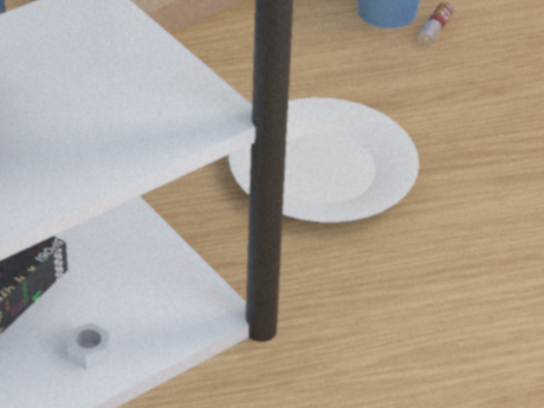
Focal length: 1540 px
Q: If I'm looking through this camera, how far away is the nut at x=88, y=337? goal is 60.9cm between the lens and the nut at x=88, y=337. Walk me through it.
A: Actual span ≈ 2.7 cm
Edges: (68, 346), (109, 346)
Span in pixels = 109 - 68 = 41 px
Depth = focal length · actual span / span in pixels = 1540 · 2.7 / 41 = 101.4 cm
